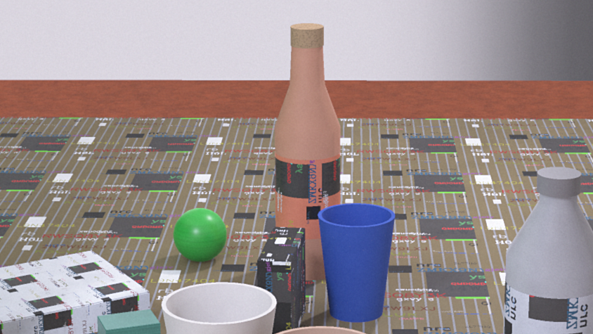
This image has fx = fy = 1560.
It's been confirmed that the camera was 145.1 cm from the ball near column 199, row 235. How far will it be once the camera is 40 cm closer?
That would be 105.1 cm.

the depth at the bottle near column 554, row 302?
That's 106.1 cm.

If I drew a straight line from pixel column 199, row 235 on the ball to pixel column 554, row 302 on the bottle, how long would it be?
It comes to 47.2 cm.

